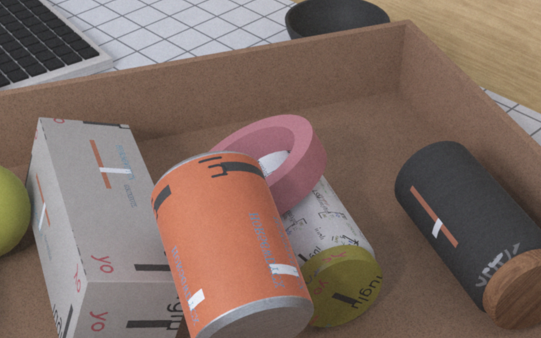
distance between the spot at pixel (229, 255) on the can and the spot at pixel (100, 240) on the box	11 centimeters
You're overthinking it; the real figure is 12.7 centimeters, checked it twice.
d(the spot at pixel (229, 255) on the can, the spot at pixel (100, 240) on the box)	12.7 centimeters
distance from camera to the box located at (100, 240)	67.9 centimeters
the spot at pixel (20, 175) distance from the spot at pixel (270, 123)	26.8 centimeters
